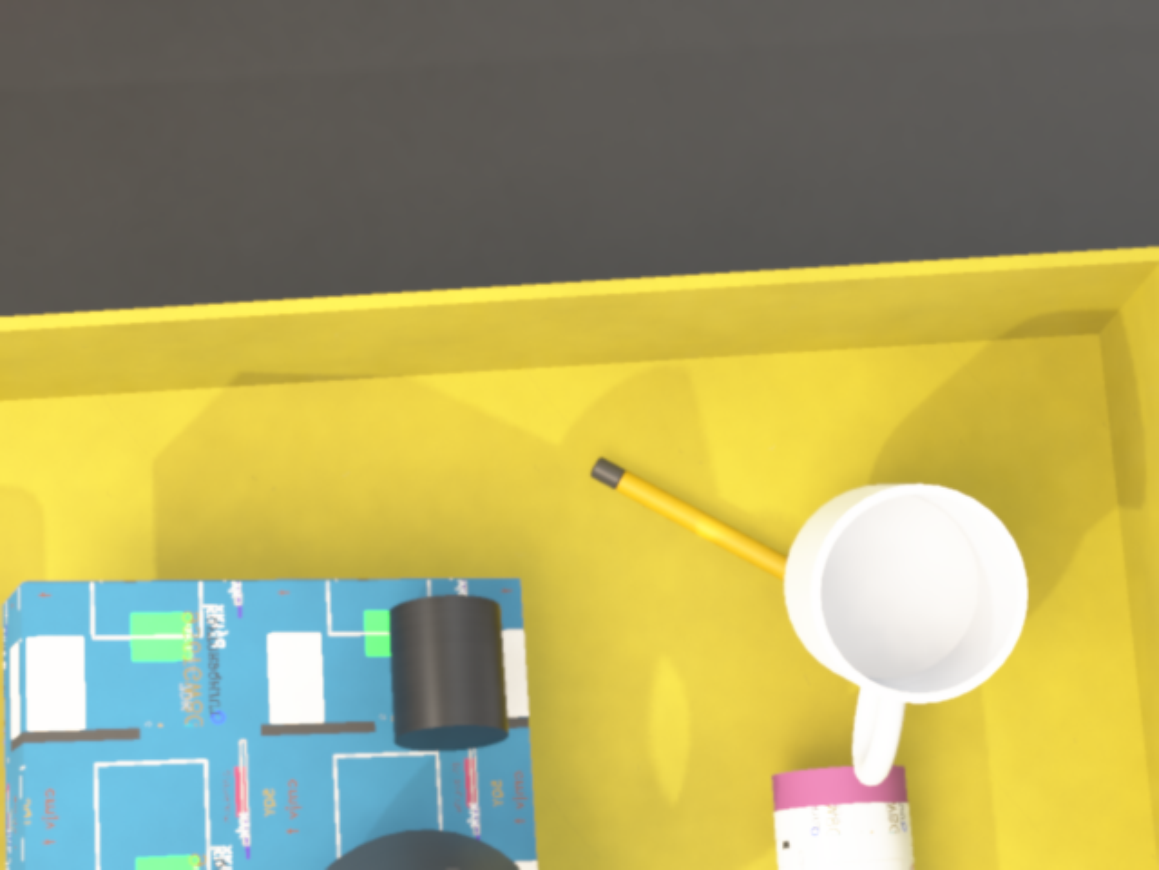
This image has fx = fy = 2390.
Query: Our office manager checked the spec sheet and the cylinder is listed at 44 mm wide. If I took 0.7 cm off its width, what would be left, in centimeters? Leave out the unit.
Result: 3.7
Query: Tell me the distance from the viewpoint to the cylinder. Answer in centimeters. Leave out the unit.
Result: 92.7
